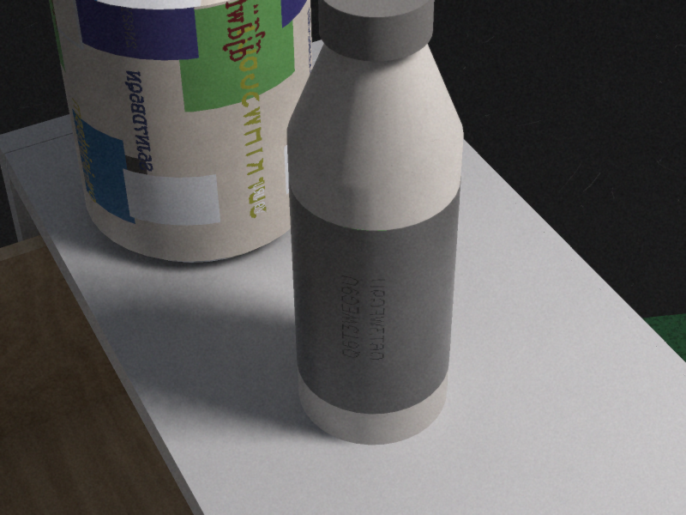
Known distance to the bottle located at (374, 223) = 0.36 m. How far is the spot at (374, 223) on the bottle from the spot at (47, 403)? Straight line: 0.3 m.
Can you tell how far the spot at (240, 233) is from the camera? 0.475 m from the camera.
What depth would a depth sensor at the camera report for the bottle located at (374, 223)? 0.36 m, as you mentioned.
